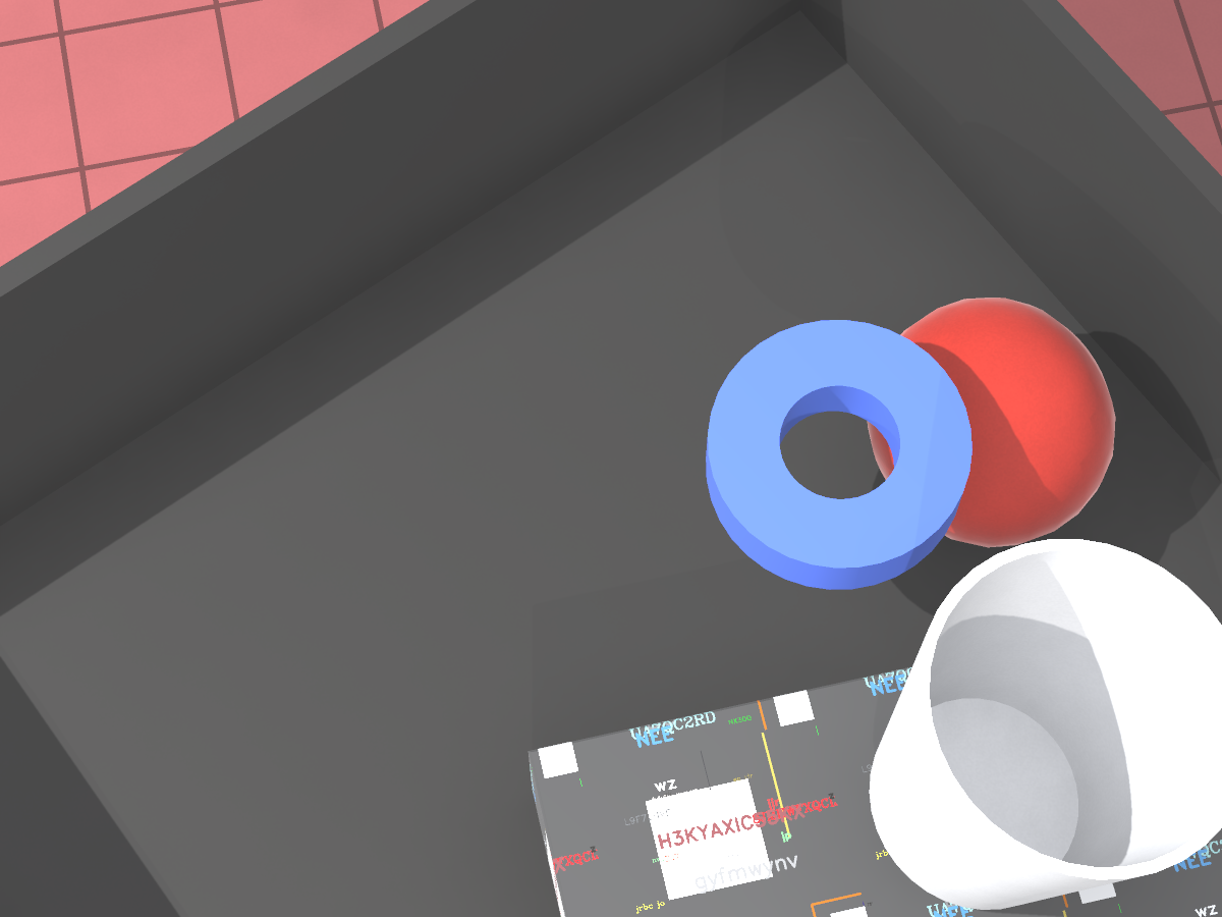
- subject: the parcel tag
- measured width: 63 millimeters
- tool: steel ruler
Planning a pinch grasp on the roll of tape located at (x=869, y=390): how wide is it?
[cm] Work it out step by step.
Depth: about 77.7 cm
Edge pixels: (711, 412), (961, 495)
Span in pixels = sqrt((961 - 711)^2 + (495 - 412)^2) = 263 px
Focal length: about 2940 px
Physical span = depth * span in pixels / focal length = 77.7 * 263 / 2940 = 7.0 cm
